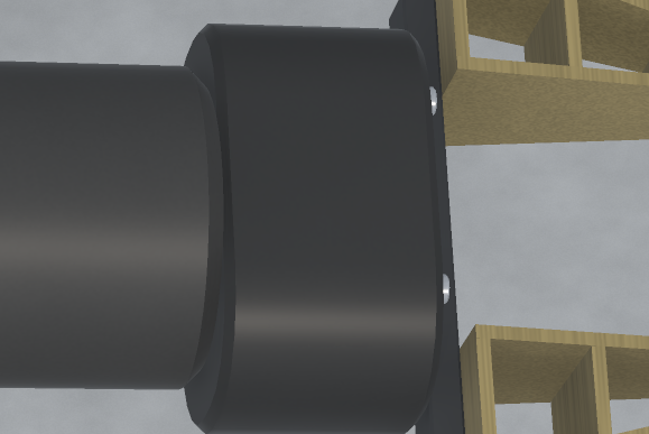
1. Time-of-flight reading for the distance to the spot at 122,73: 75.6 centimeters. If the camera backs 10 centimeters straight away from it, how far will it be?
It works out to 85.6 centimeters.
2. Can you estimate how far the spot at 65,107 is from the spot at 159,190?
It comes to 2.1 centimeters.
